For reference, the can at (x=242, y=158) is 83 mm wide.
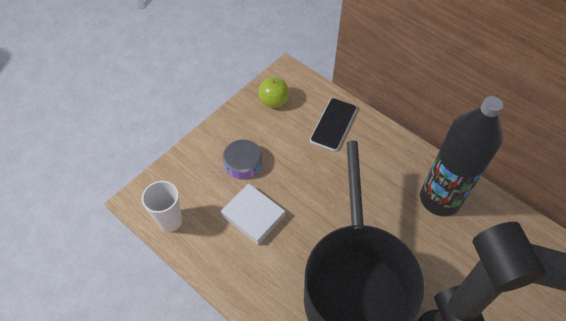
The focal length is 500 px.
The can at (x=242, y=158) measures 83 mm across.
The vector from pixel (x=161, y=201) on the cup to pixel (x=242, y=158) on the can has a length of 191 mm.
